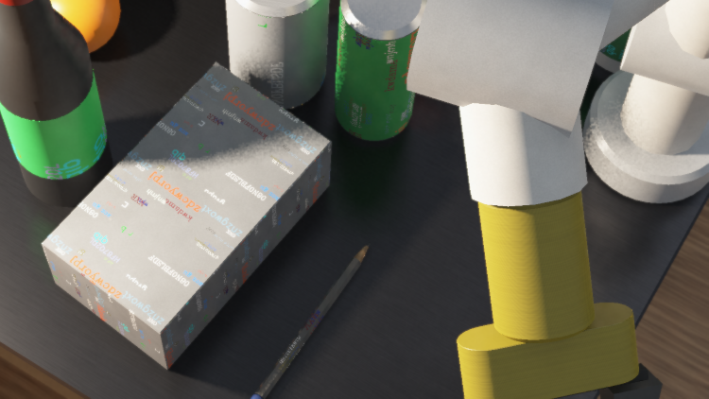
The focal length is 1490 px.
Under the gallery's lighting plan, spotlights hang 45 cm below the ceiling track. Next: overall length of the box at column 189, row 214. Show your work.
Depth ≈ 93.9 cm
Edges: (97, 315), (280, 106)
Size in pixels = √((280 − 97)² + (315 − 106)²) = 278 px
True size = depth × size in pixels / focal length = 93.9 × 278 / 1490 = 17.5 cm
